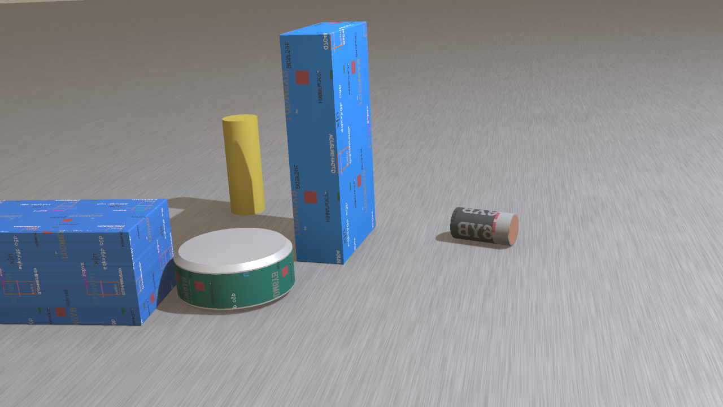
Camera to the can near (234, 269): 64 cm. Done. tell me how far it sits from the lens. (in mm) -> 640 mm.
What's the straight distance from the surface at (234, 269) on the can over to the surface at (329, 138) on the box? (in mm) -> About 146 mm.
